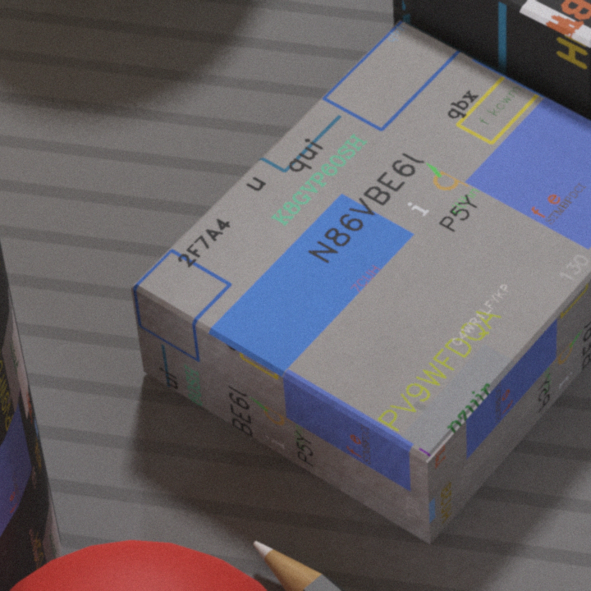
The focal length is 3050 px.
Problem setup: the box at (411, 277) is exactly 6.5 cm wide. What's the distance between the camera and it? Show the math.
True size ≈ 6.5 cm (from the question)
Edges: (258, 441), (554, 101)
Apparent size = √((554 - 258)² + (441 - 101)²) = 451 px
Depth = focal length · true size / apparent size = 3050 · 6.5 / 451 = 44.0 cm
